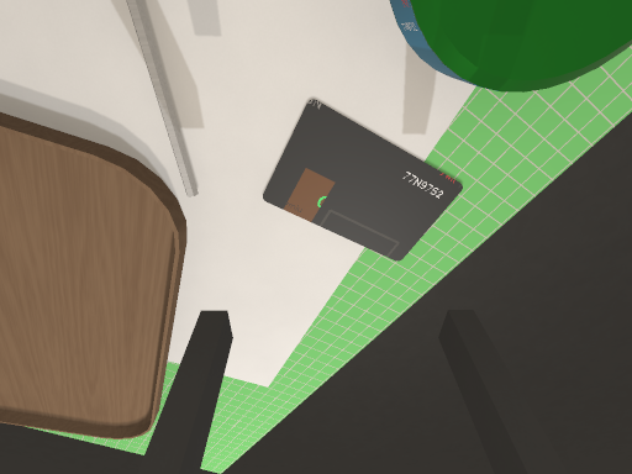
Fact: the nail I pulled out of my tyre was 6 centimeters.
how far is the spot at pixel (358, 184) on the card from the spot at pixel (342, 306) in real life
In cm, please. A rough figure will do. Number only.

9

